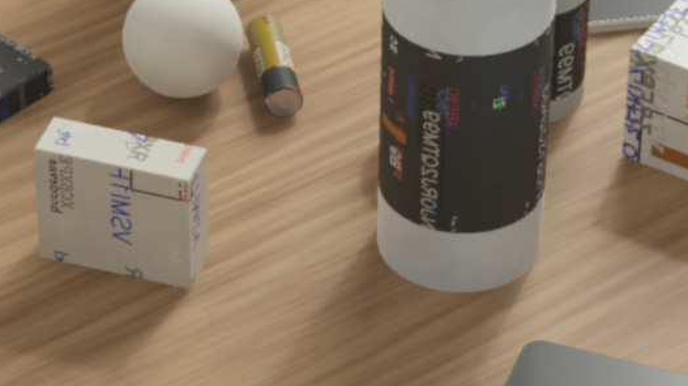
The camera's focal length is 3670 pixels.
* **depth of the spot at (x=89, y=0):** 7 feet
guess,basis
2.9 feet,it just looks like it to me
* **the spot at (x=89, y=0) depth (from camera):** 7 feet
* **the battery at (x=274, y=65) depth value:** 6.7 feet
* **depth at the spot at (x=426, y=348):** 6.2 feet
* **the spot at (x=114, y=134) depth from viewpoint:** 6.3 feet
